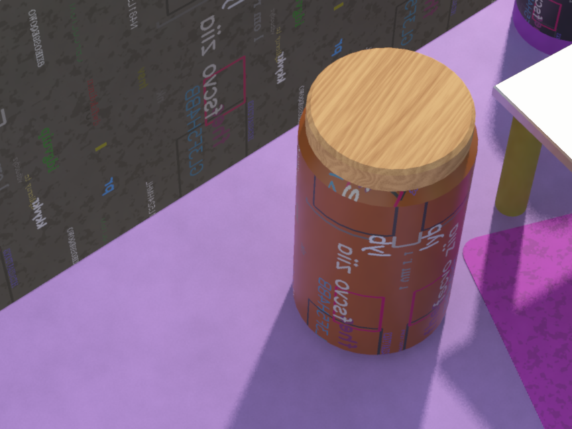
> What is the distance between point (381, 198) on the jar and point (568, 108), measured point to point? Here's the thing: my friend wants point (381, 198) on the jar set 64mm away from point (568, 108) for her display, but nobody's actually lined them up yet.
About 131mm.
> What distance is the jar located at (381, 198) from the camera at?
Estimated at 631mm.
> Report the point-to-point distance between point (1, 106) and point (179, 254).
I get 236mm.
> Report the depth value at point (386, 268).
Close to 669mm.
